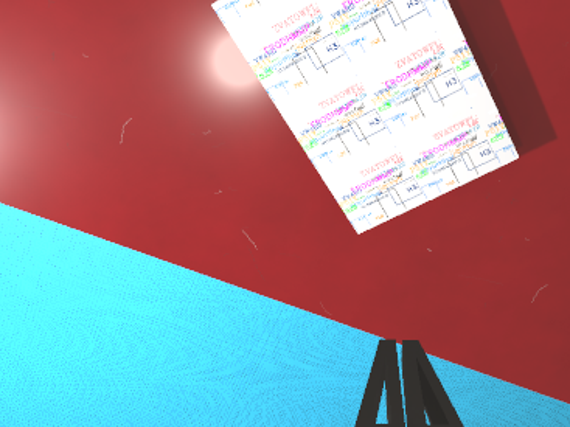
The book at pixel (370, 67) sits 31.9 centimetres from the camera.
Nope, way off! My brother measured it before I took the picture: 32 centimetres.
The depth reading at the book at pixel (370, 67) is 32 centimetres.
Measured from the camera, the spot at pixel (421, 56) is 31.1 centimetres away.
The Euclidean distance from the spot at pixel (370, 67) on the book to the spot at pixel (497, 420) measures 159.8 centimetres.
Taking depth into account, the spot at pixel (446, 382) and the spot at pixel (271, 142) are 137.4 centimetres apart.
